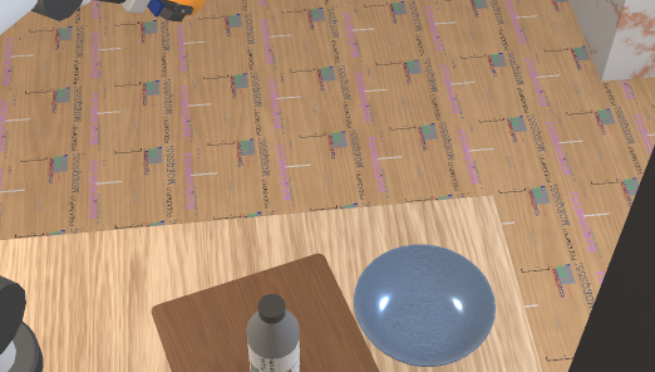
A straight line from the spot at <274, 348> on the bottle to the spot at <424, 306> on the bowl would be 249 mm long.
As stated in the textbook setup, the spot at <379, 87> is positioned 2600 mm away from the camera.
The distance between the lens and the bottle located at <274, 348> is 1204 mm.
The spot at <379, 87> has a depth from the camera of 2600 mm.
